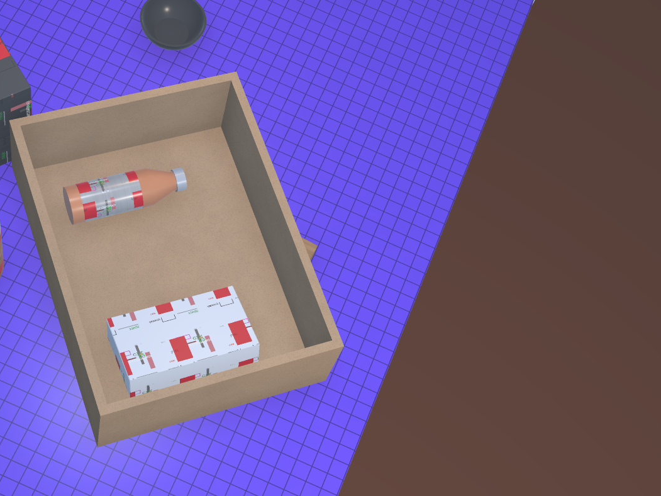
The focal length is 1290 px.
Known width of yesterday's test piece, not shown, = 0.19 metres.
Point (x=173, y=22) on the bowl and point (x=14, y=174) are 0.33 metres apart.
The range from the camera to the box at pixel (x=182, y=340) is 1.57 metres.
